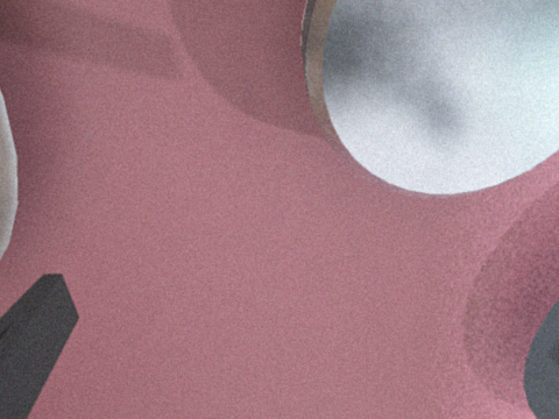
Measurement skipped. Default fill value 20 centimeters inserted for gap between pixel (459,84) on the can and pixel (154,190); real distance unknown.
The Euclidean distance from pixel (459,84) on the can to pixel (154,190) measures 11.4 centimeters.
